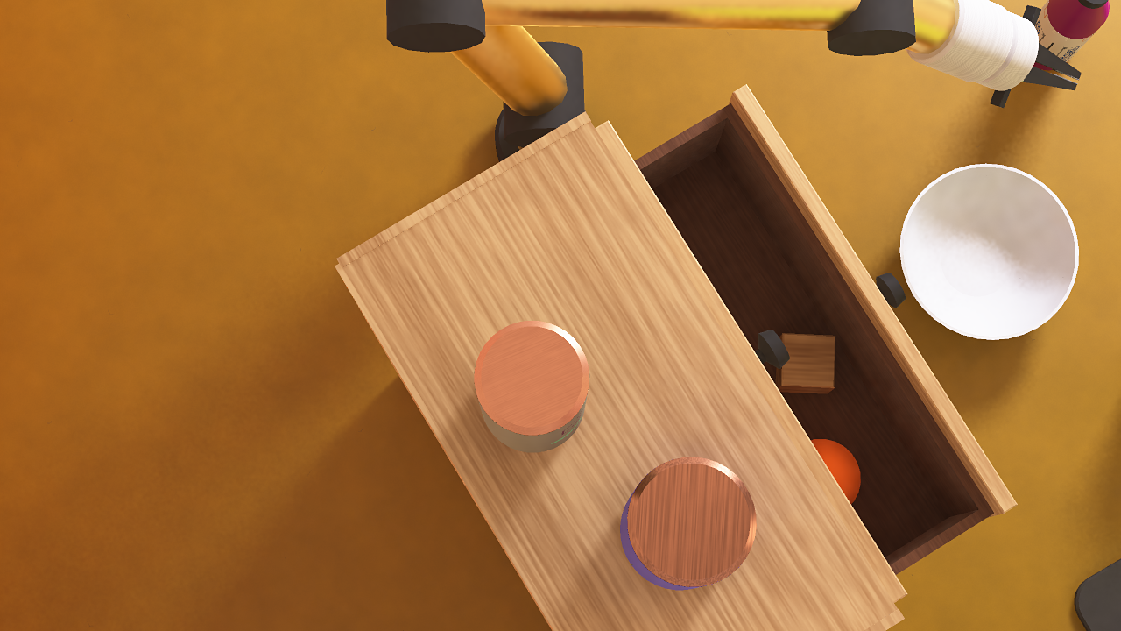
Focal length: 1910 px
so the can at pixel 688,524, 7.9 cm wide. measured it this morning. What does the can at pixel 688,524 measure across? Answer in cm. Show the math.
Actual size = 7.9 cm (given)
Answer: 7.9 cm
